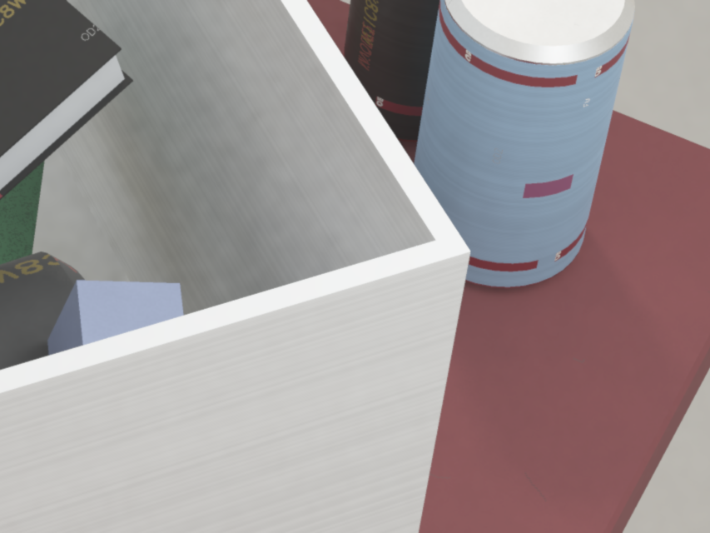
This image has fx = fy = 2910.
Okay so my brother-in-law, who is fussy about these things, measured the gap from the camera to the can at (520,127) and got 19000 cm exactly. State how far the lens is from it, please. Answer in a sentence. That 19000 cm doesn't fit this picture. I'd estimate 99.3 cm.
